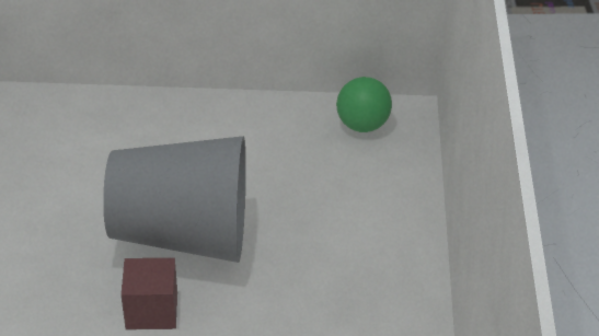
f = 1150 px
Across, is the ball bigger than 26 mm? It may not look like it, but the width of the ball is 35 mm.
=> Yes.
